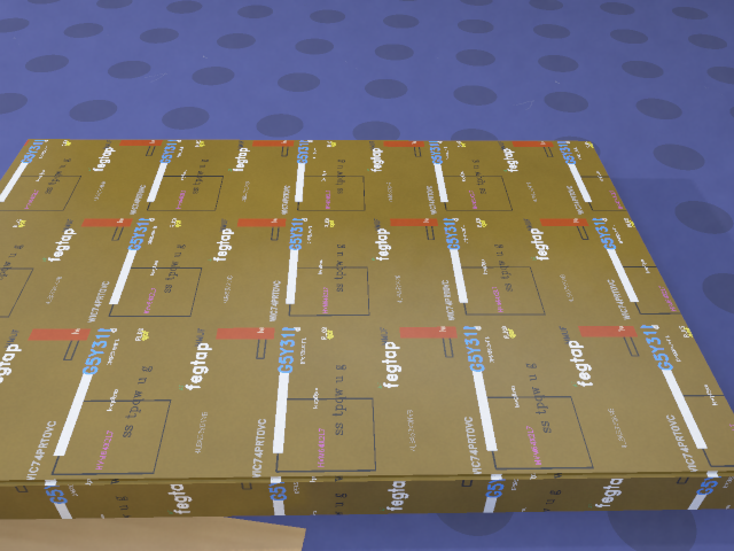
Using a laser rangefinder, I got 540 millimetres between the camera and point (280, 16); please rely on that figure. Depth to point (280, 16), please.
540 millimetres
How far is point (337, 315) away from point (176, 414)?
~70 millimetres
